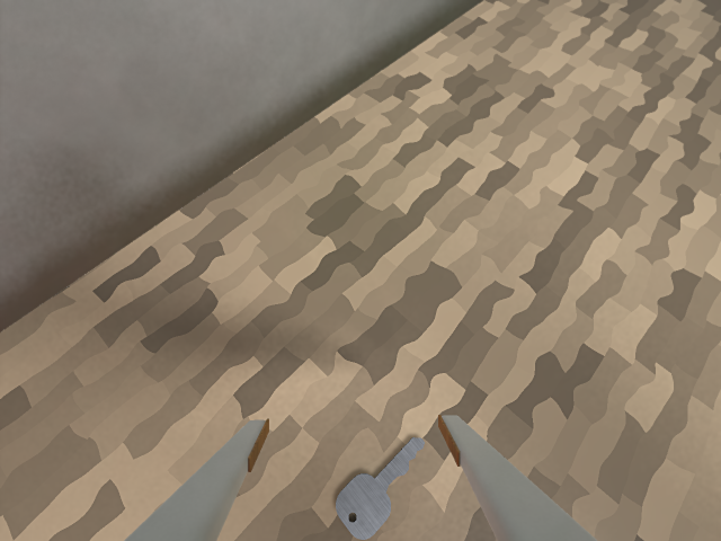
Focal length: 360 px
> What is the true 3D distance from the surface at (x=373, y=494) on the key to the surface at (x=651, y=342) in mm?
roughly 189 mm
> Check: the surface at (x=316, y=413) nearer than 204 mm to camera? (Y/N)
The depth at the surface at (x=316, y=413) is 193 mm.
Y
